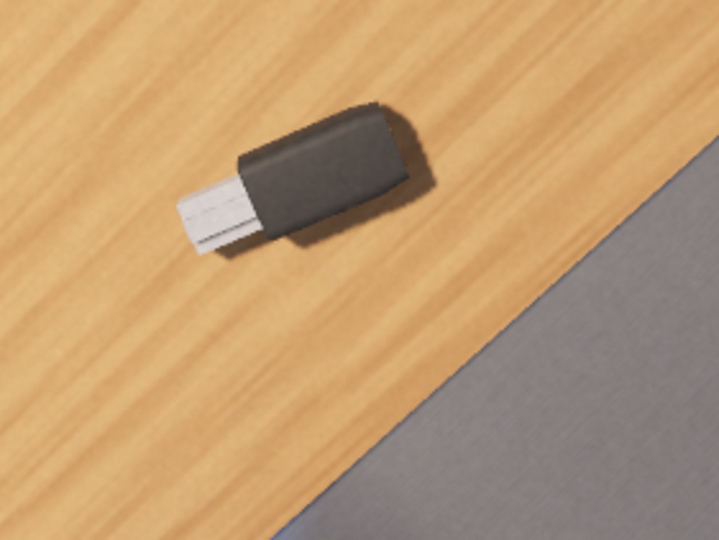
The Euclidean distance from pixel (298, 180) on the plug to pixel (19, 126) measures 6 cm.
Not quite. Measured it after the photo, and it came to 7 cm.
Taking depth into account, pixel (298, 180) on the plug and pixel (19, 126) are 7 cm apart.
